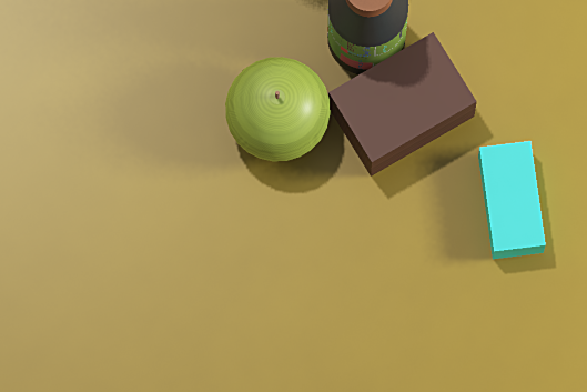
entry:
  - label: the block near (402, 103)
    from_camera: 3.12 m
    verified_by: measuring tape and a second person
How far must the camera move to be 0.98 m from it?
2.14 m
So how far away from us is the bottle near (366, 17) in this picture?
3.06 m
